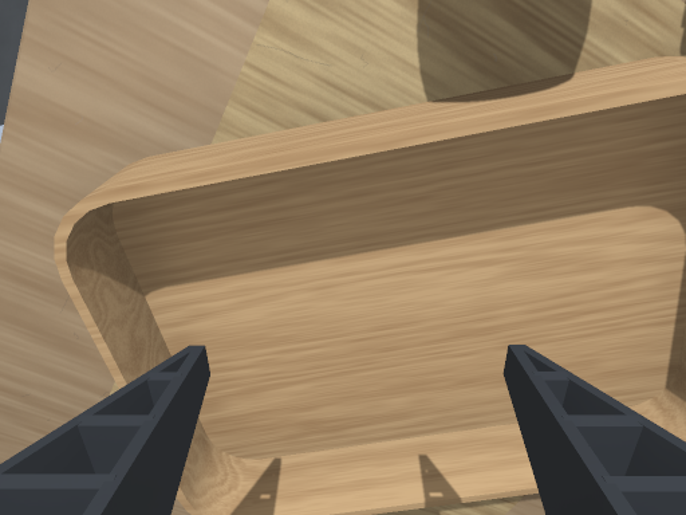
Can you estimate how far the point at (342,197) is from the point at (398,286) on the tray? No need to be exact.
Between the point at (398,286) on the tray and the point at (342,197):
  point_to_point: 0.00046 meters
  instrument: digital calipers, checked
It looks closer to 0.06 meters, so I'd double-check that 0.00046 meters.

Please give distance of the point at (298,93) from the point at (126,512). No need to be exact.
0.17 meters

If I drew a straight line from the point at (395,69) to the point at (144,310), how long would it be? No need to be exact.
0.17 meters

